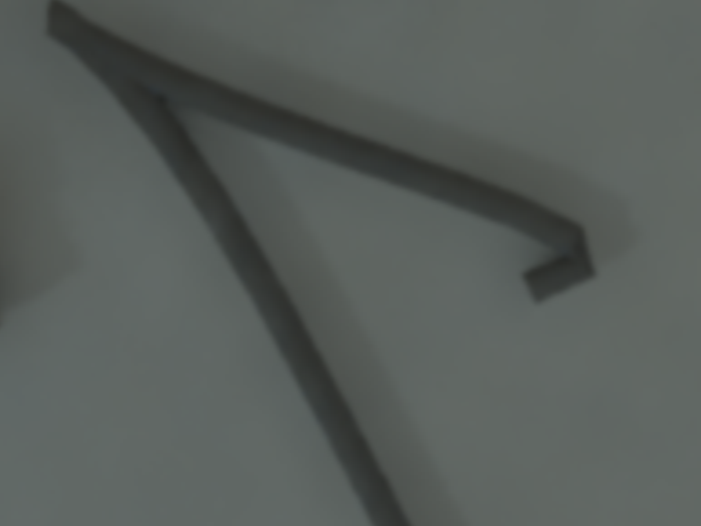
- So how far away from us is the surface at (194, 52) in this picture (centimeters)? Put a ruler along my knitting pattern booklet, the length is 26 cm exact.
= 31.5
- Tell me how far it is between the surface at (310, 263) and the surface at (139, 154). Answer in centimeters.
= 3.9
